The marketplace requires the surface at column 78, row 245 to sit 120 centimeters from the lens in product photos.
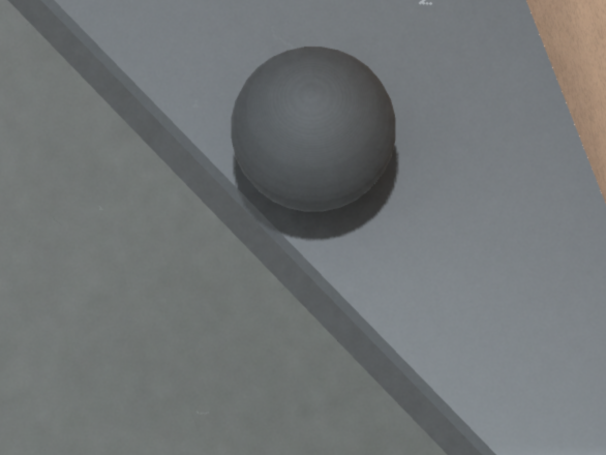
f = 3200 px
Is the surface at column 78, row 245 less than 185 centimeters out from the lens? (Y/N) Y
